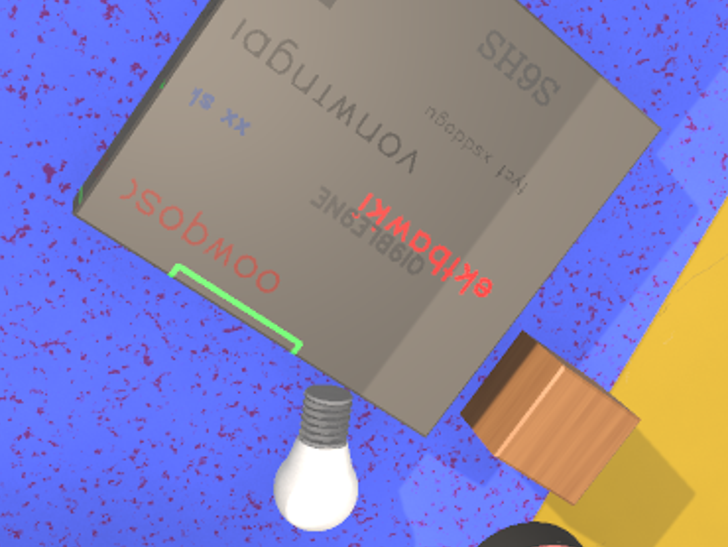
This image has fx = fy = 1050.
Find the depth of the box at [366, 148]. Roughly 10.3 inches.
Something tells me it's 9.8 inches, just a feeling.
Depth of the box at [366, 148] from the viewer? Roughly 10.3 inches.
